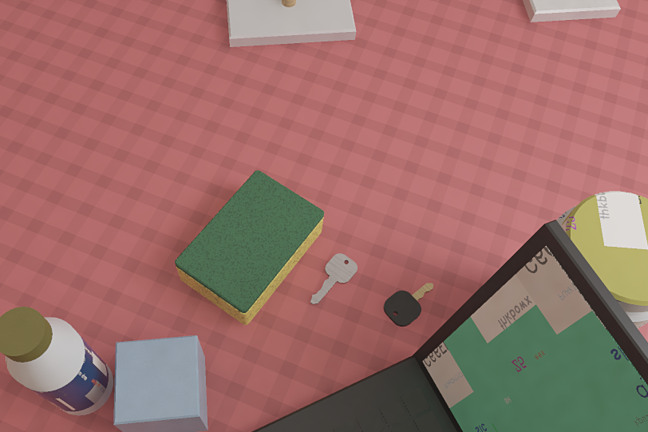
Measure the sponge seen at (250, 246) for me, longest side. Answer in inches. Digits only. 4.5
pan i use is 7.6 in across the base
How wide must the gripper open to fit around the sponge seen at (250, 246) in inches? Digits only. 3
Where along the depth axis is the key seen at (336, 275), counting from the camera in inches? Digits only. 20.1
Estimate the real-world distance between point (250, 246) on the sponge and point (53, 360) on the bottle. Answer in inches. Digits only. 7
